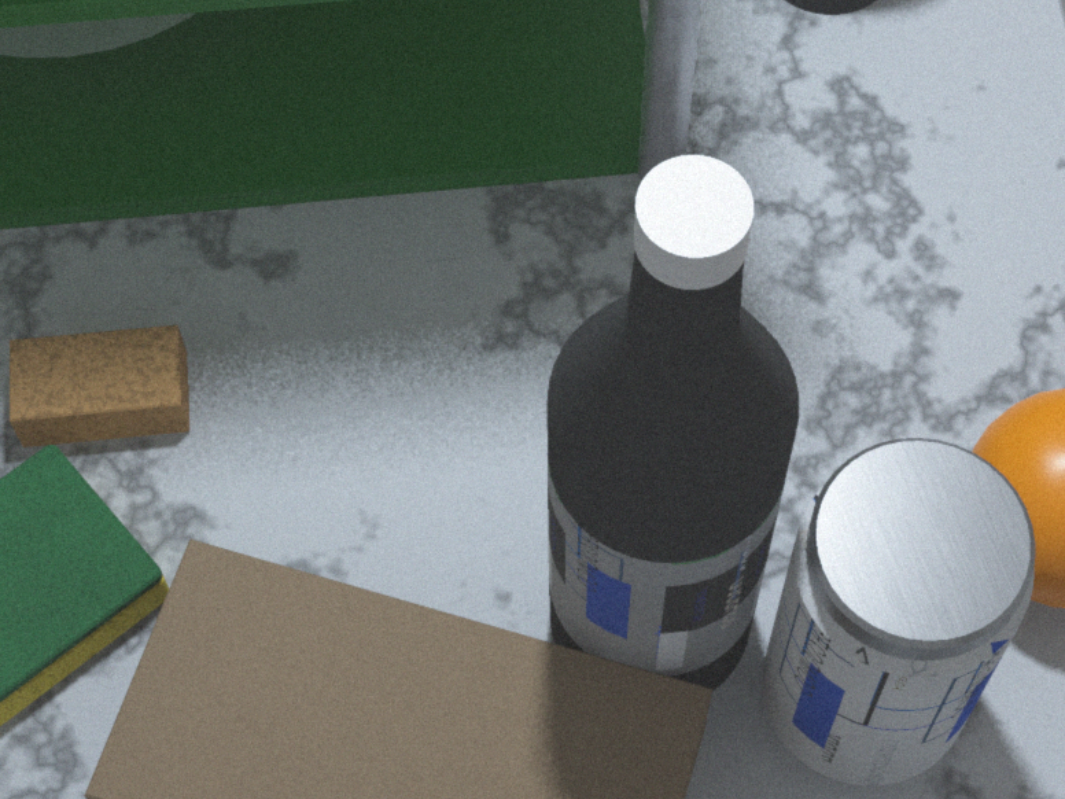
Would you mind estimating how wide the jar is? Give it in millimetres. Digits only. 74
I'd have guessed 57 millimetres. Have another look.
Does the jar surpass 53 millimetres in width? Yep.
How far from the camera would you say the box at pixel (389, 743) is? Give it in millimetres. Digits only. 751
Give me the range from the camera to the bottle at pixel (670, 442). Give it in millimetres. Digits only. 626
